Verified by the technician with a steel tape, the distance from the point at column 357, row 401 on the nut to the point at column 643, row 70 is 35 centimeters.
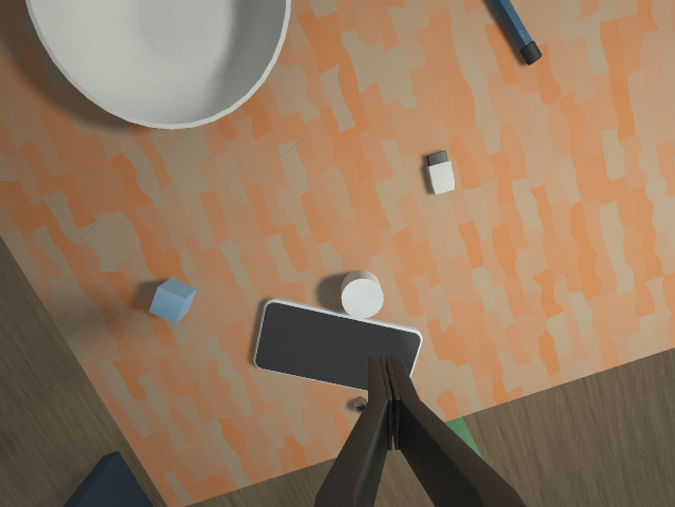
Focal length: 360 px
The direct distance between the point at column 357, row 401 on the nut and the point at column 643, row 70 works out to 35 centimeters.
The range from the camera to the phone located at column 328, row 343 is 31 centimeters.
